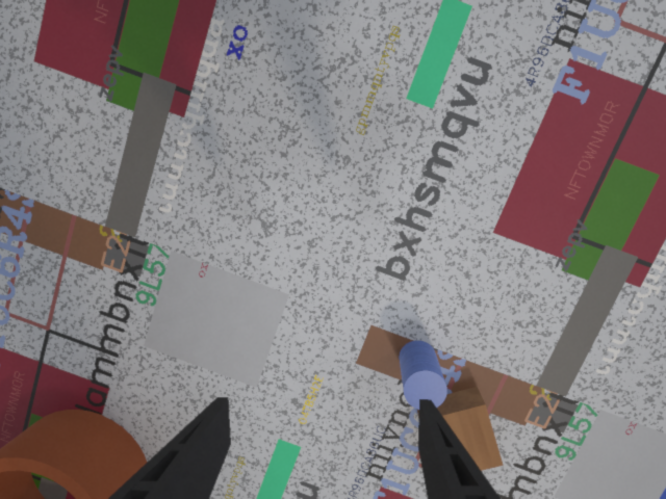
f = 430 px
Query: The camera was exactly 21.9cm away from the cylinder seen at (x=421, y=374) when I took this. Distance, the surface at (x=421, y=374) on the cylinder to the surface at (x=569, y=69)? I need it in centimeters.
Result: 17.8
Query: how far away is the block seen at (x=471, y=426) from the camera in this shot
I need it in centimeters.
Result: 24.2
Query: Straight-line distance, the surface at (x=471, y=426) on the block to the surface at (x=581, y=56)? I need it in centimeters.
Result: 21
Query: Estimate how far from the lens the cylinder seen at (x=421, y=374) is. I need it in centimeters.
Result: 21.9
